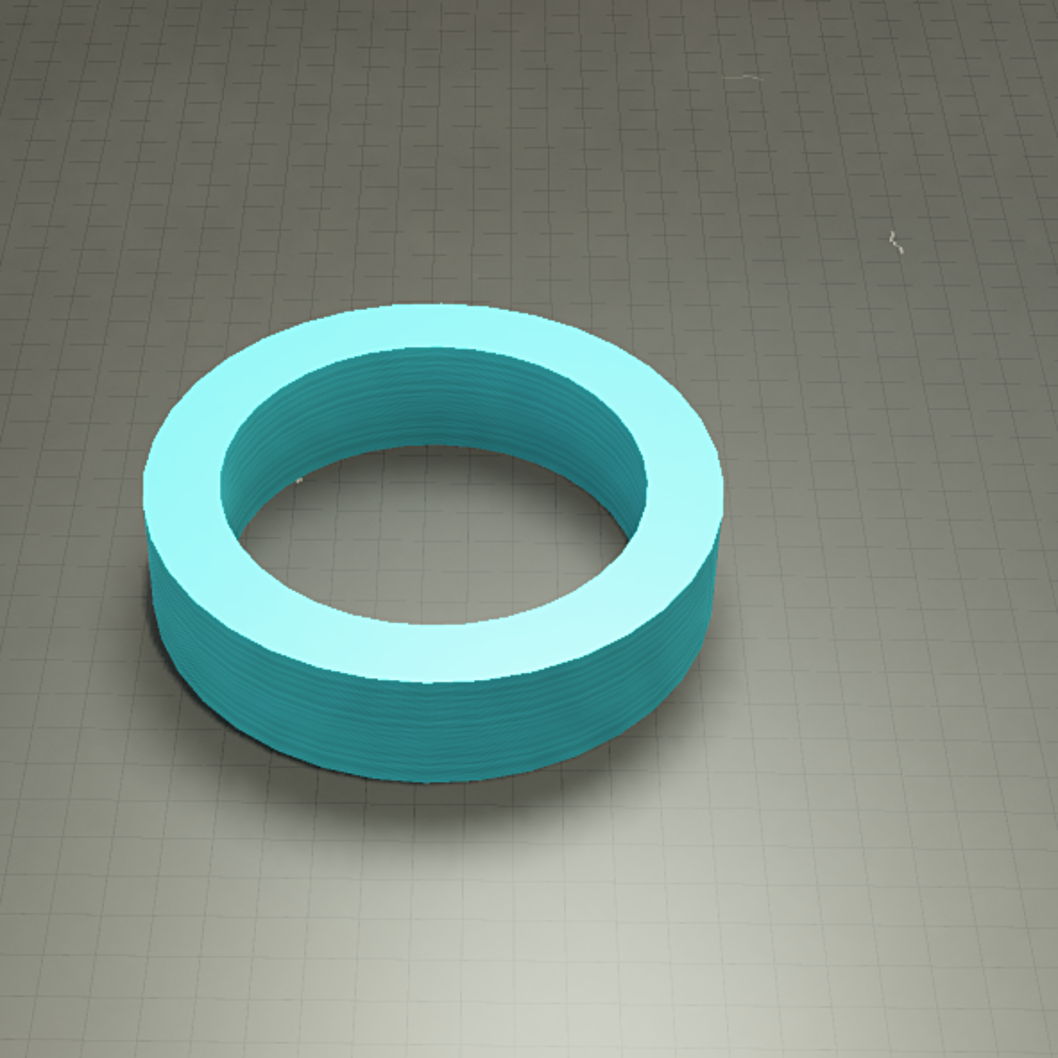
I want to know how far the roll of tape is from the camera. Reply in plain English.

16 inches or so.

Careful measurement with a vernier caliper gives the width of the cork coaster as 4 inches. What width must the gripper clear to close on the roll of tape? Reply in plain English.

I'd say 4 inches.

